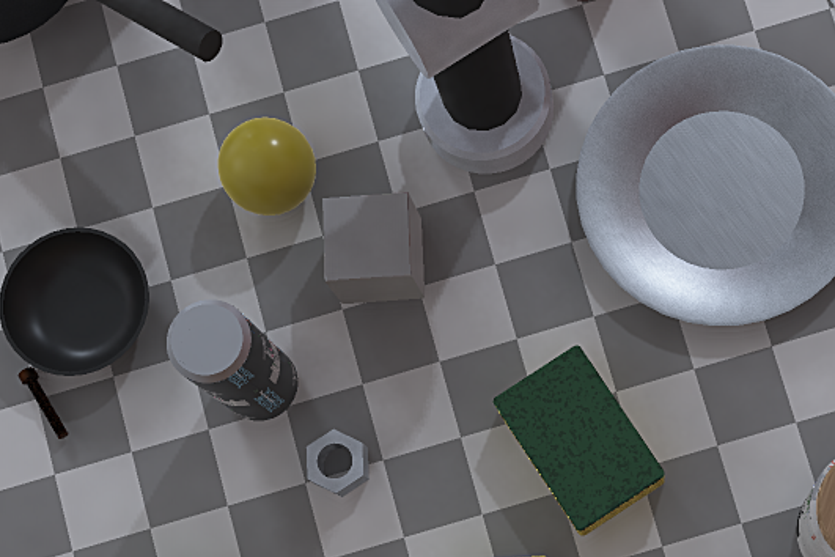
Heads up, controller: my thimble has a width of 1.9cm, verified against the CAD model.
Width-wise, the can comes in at 5cm.
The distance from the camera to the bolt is 111cm.
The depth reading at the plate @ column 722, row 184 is 111.6cm.
